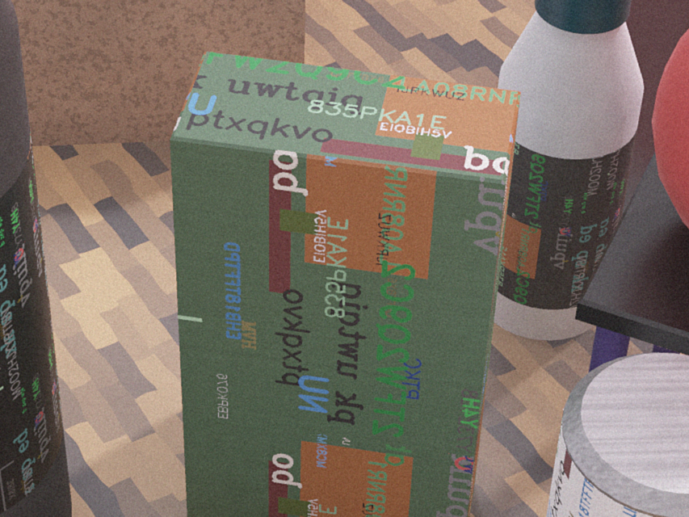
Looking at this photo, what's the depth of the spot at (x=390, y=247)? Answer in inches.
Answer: It's about 18.6 in away.
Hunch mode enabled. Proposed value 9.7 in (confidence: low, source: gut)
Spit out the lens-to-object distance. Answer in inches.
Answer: It's about 18.6 in away.
